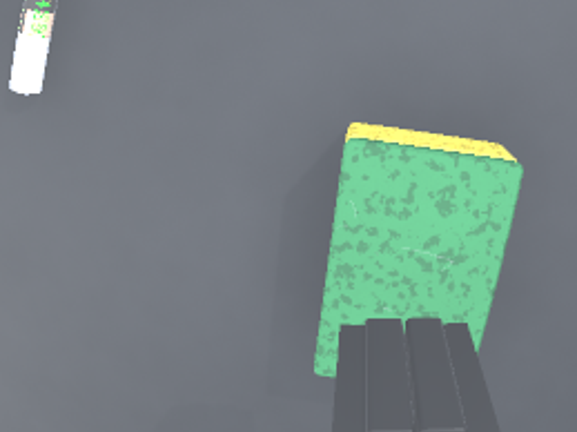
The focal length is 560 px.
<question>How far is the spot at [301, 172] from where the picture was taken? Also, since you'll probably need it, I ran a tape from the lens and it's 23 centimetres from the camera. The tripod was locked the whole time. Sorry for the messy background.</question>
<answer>23 centimetres</answer>
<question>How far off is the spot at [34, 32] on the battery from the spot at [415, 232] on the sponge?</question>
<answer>17.5 centimetres</answer>
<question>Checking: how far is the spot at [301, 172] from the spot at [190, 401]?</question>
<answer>13.8 centimetres</answer>
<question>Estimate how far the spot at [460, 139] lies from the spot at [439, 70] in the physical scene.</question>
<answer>2.8 centimetres</answer>
